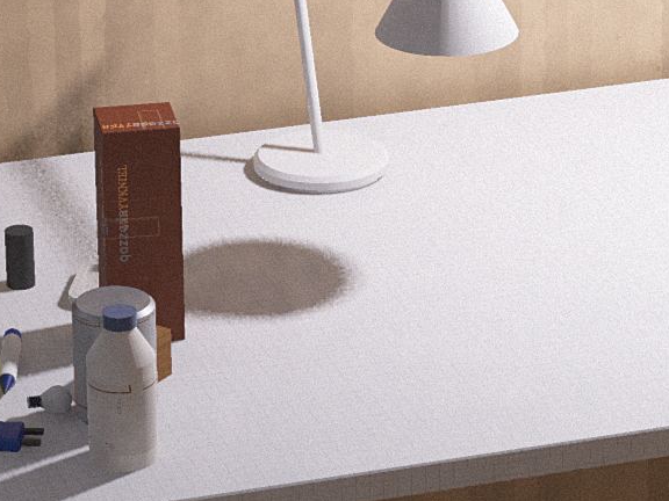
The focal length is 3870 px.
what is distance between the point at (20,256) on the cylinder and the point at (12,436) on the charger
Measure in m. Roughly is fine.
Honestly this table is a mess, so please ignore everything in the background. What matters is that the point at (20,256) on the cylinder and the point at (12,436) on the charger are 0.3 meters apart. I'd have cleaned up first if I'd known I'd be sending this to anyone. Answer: 0.3
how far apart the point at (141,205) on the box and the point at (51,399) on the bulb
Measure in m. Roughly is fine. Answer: 0.2
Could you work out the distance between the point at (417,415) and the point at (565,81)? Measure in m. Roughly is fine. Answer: 0.7
